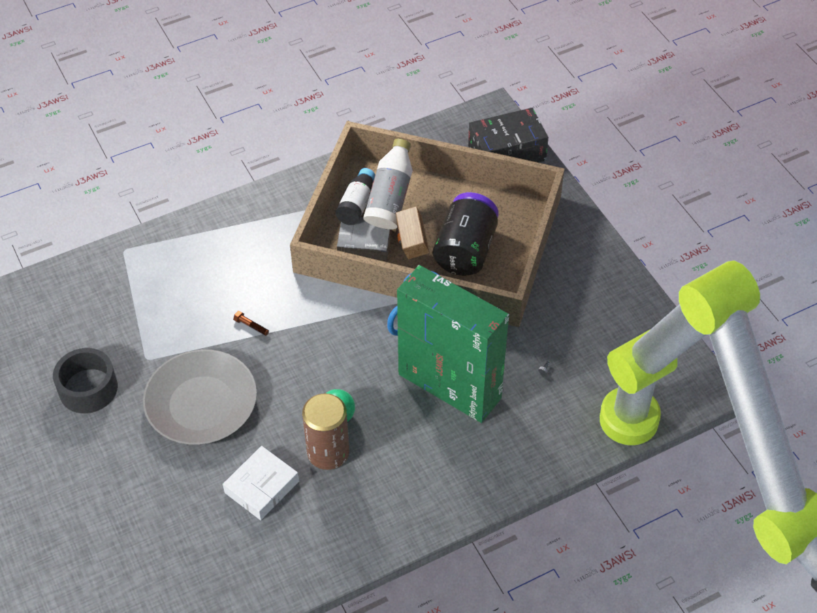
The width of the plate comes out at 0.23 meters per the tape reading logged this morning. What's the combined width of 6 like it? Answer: 1.38 meters
